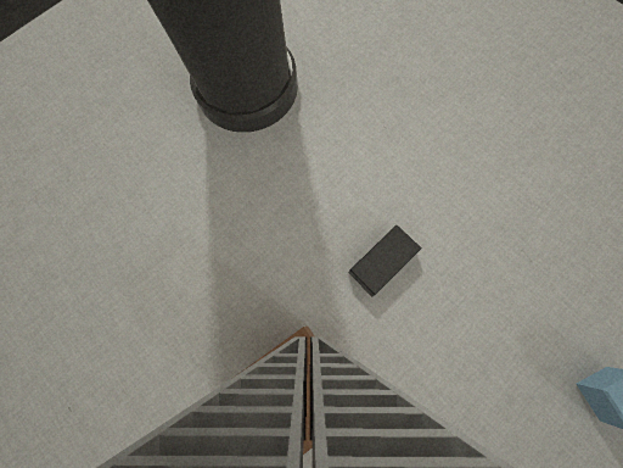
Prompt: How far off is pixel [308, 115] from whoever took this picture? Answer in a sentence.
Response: The range from the camera to pixel [308, 115] is 28.6 cm.

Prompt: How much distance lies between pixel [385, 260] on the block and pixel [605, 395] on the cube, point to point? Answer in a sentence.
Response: The straight-line distance between pixel [385, 260] on the block and pixel [605, 395] on the cube is 15.2 cm.

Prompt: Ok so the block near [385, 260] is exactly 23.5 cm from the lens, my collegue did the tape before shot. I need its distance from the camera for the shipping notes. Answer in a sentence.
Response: Relative to the camera, the block near [385, 260] sits at a depth of 23.5 cm.

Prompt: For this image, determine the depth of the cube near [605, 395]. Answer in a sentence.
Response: The cube near [605, 395] sits 20.1 cm from the camera.

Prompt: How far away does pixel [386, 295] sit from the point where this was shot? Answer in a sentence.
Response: The distance between the lens and pixel [386, 295] is 24.4 cm.

